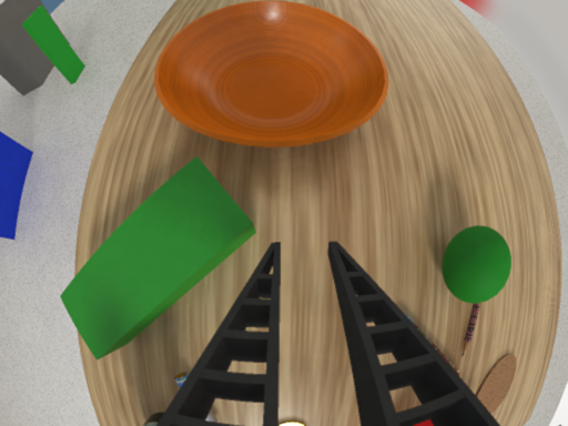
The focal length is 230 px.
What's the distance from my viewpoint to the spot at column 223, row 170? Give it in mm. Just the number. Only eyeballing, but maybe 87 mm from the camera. 149
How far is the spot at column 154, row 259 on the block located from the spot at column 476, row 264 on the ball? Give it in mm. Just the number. 182
